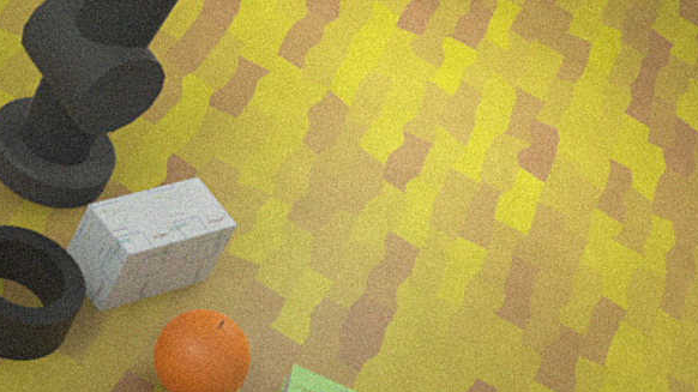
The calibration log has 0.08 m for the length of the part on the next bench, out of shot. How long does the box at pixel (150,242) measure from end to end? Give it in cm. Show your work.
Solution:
Depth ≈ 173.8 cm
Edge pixels: (77, 263), (230, 217)
Size in pixels = √((230 - 77)² + (263 - 217)²) = 160 px
Focal length ≈ 1920 px
Physical size = depth · size in pixels / focal length = 173.8 · 160 / 1920 = 14.5 cm
